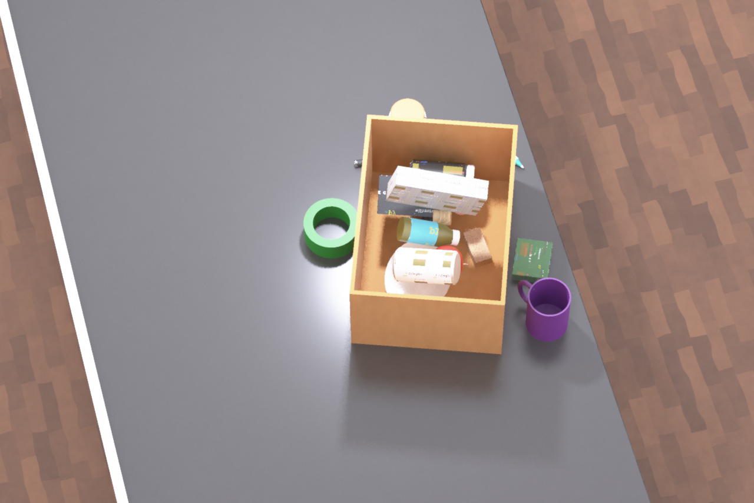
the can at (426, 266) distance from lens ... 17.2 ft
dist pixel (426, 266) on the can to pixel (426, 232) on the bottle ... 0.3 ft
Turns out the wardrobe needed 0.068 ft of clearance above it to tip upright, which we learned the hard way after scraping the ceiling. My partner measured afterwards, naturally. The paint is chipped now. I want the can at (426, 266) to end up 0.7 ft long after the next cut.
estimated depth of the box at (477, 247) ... 18 ft
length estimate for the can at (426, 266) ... 0.4 ft
